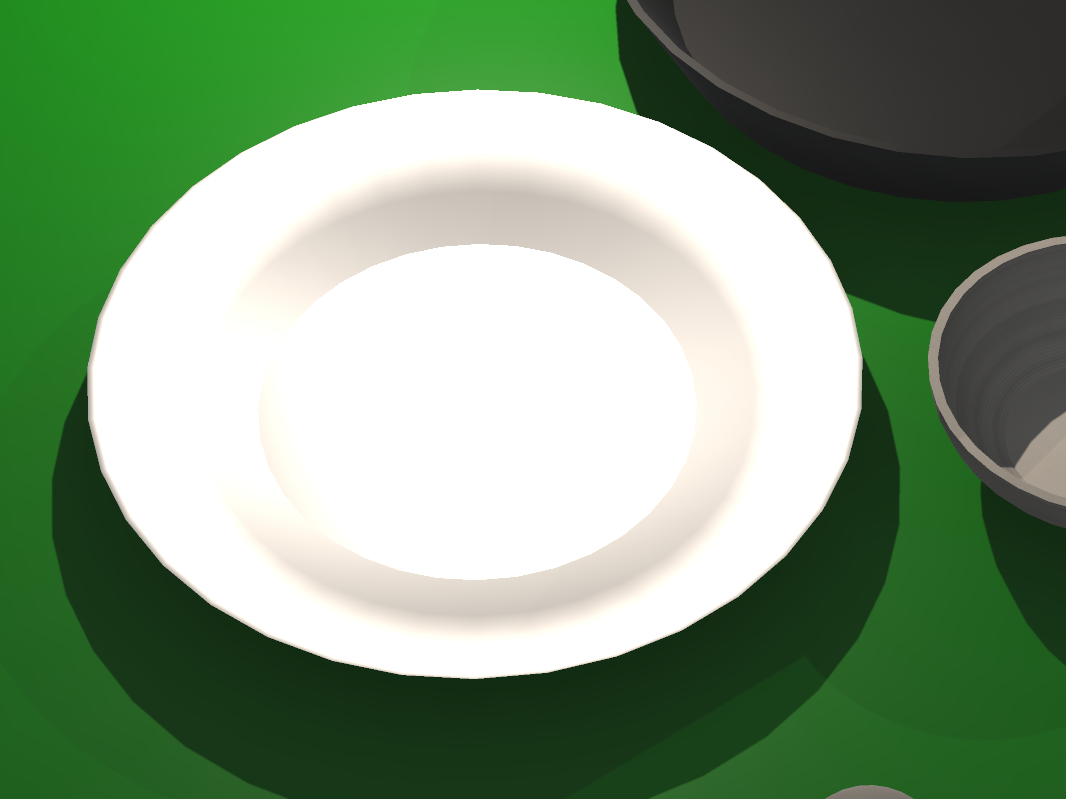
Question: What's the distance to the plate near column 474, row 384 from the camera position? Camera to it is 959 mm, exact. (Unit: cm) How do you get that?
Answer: Depth = 95.9 cm (your figure)
There's nothing to calculate: the depth is 95.9 cm.
